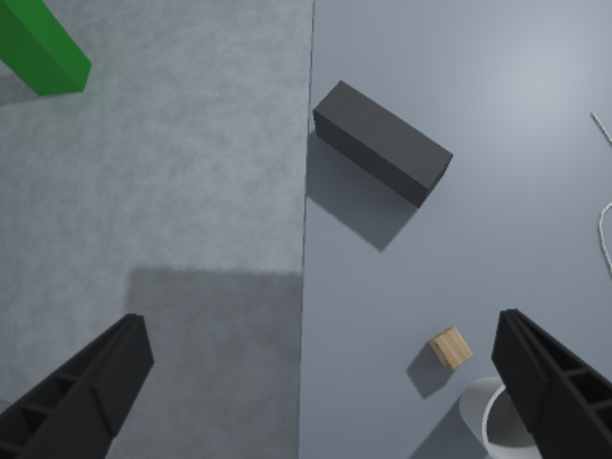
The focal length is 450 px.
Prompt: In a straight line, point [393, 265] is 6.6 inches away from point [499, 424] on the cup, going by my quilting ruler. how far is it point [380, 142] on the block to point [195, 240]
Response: 36.6 inches.

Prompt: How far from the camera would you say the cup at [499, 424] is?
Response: 13 inches.

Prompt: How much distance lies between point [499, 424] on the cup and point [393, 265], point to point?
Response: 6.6 inches.

